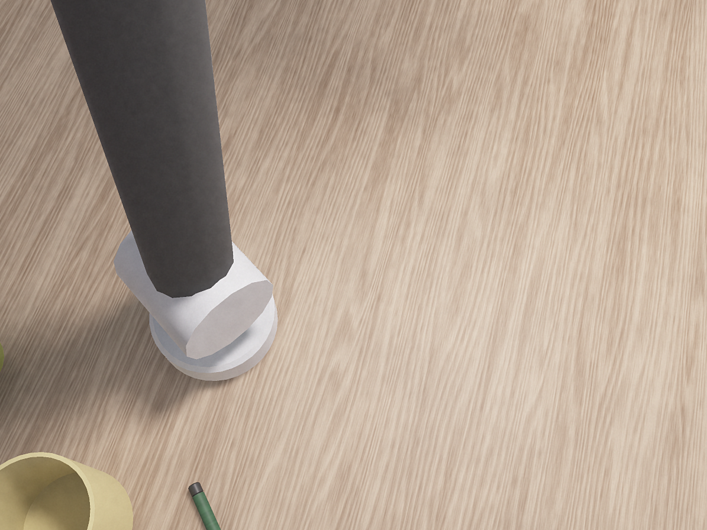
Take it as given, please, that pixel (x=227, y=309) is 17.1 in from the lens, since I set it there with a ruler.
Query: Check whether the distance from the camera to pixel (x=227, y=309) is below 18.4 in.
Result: Yes.
